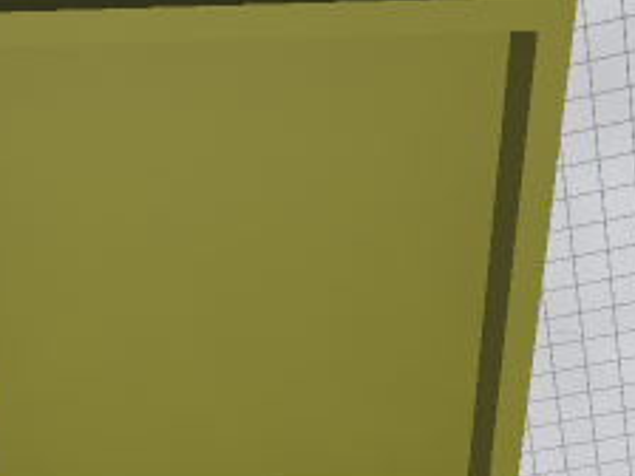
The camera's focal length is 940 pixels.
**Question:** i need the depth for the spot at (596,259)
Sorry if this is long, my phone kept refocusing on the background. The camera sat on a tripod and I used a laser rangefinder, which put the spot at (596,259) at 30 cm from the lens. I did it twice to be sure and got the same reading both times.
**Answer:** 30 cm

